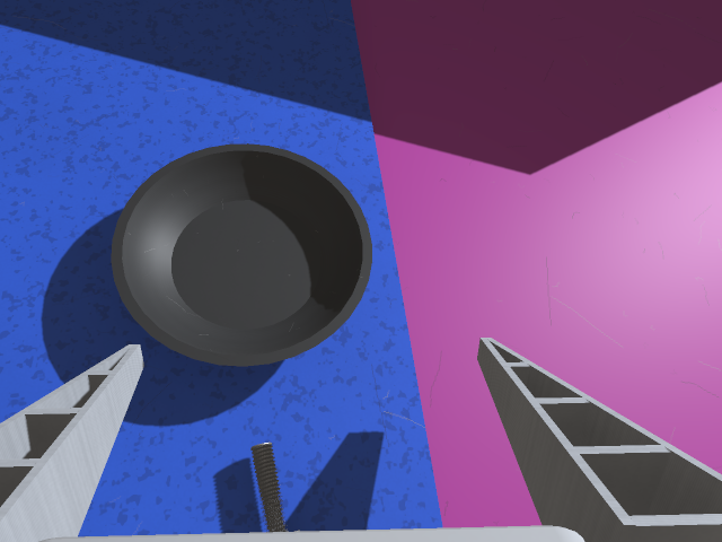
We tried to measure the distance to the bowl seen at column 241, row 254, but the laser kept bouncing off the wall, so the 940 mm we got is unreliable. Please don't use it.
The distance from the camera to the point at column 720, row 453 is 162 mm.
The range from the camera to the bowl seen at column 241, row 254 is 157 mm.
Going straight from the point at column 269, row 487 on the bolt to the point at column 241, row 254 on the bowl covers 70 mm.
